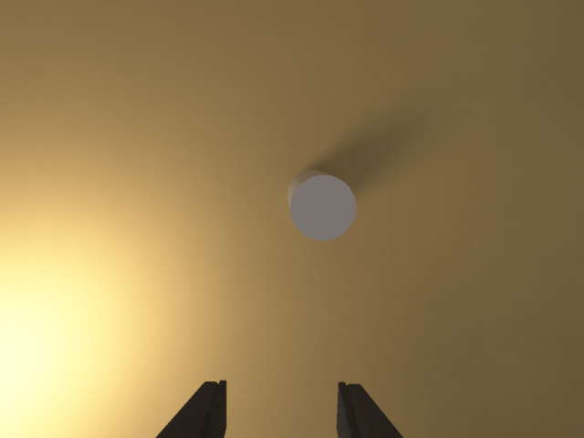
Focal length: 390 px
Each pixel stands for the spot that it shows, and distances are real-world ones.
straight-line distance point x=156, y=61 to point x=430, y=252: 20.1 cm
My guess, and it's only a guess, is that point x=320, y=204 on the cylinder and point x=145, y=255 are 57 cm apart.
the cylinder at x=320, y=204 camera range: 17.9 cm
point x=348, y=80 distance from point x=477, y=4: 8.5 cm
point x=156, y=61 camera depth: 22.3 cm
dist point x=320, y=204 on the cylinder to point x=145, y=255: 12.5 cm
